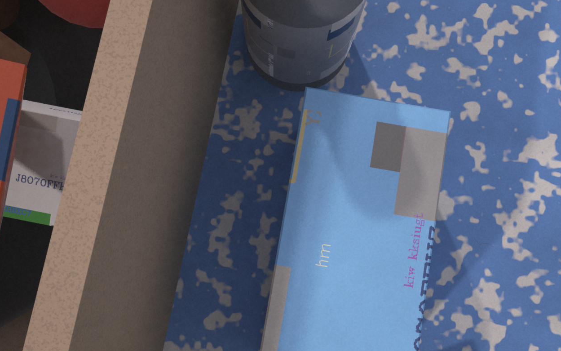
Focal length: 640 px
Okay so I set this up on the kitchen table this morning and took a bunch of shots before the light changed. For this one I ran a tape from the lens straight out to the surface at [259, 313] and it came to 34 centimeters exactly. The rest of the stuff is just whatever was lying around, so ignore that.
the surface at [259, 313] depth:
34 centimeters
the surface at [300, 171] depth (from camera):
27 centimeters
